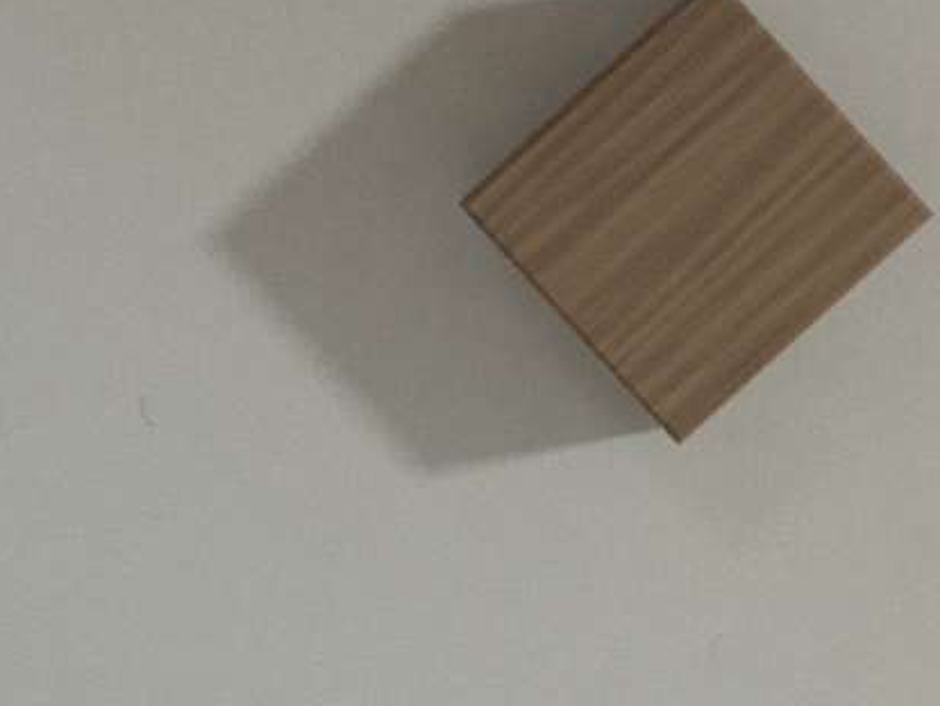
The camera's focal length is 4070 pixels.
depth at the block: 52.7 cm
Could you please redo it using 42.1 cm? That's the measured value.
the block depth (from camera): 42.1 cm
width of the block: 3.6 cm
